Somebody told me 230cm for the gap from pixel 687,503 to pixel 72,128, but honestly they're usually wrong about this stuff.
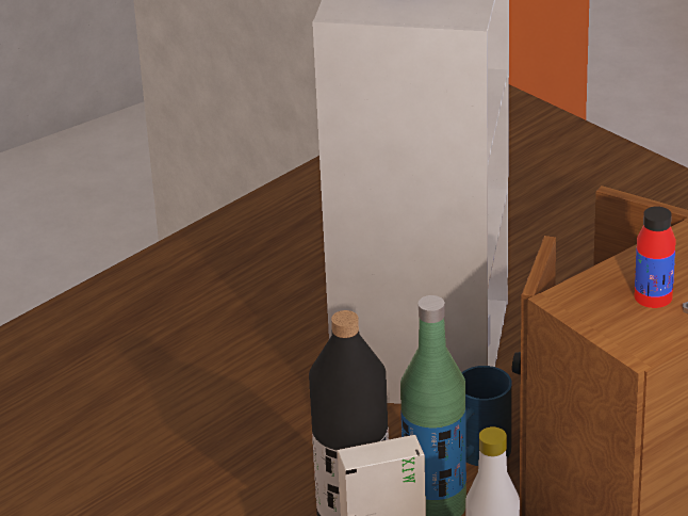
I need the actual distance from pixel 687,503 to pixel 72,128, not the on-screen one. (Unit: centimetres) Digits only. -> 293
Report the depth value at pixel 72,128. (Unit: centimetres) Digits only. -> 512
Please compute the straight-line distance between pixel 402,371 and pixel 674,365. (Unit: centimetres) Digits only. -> 53
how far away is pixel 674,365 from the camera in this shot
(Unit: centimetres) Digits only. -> 230
